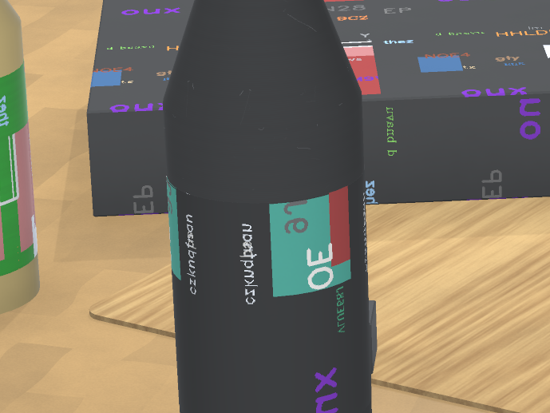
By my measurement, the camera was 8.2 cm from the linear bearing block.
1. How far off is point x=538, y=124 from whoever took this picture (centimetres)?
The z-distance from the camera to point x=538, y=124 is 115.7 cm.
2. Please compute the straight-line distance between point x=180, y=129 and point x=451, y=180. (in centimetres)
Between point x=180, y=129 and point x=451, y=180, the distance is 33.7 cm.
